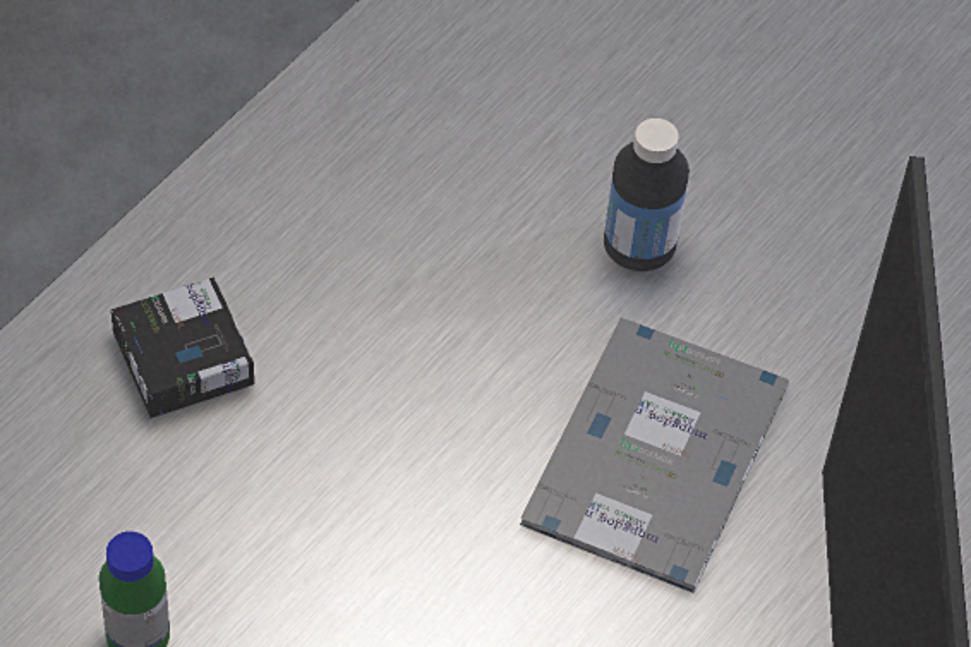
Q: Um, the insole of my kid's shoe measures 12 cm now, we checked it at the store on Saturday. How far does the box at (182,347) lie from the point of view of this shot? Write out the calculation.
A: Real span ≈ 8.2 cm
Opposite edges: (128, 365), (237, 328)
Span in pixels = √((237 - 128)² + (365 - 328)²) = 115 px
Focal length ≈ 2830 px
Distance from the camera = focal length × real span / span in pixels = 2830 × 8.2 / 115 = 201.8 cm
